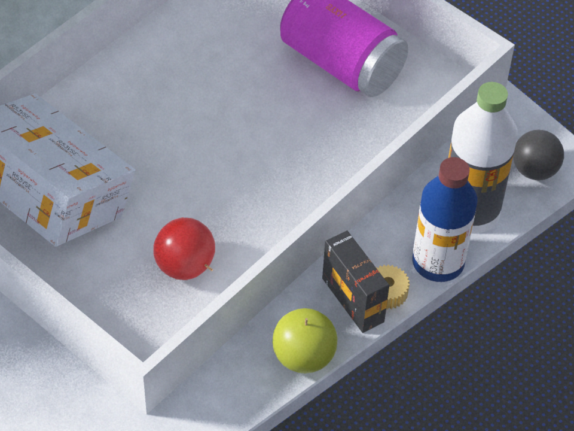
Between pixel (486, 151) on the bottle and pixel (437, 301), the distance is 0.18 m.
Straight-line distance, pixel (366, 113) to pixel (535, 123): 0.2 m.
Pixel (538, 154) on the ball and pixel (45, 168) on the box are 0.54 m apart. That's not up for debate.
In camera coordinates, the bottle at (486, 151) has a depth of 1.67 m.
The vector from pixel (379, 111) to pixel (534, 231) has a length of 0.23 m.
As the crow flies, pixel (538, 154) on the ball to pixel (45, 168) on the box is 0.54 m.
